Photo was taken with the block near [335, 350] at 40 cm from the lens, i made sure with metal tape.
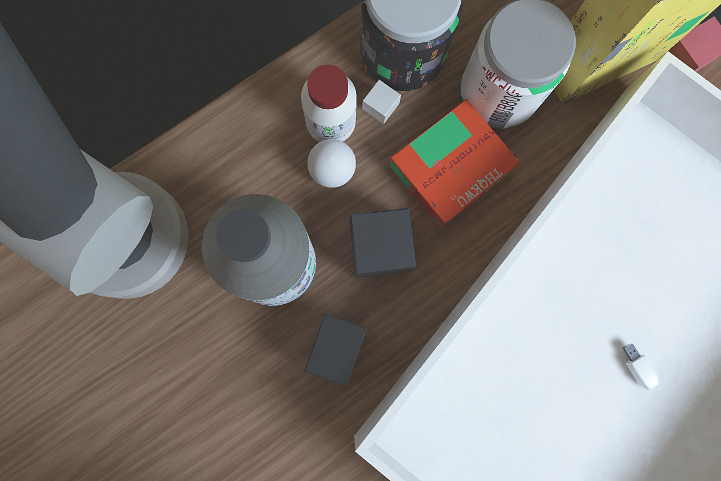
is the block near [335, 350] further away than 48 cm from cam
No.

